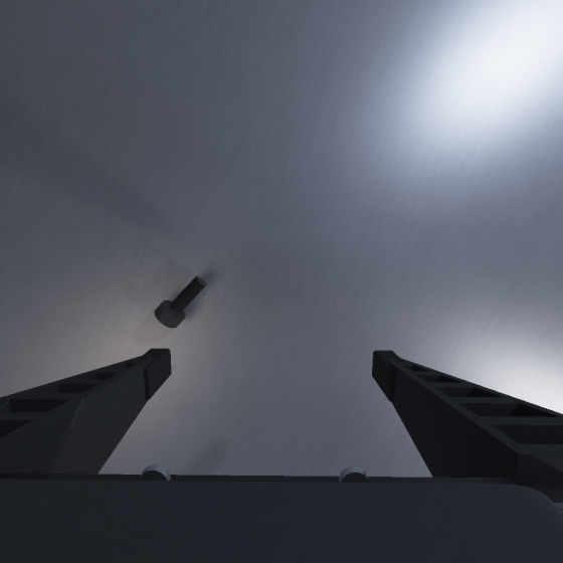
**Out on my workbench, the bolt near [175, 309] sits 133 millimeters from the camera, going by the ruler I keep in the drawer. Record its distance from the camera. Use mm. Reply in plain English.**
Using the given value, 133 millimeters.

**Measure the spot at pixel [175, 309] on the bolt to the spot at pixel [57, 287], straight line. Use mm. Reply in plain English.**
66 millimeters

